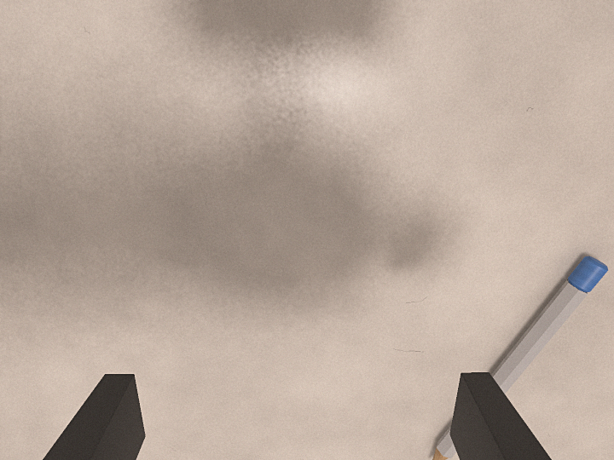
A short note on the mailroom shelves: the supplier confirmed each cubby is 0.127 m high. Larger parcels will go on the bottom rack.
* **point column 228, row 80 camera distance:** 0.137 m
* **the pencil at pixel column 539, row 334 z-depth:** 0.173 m
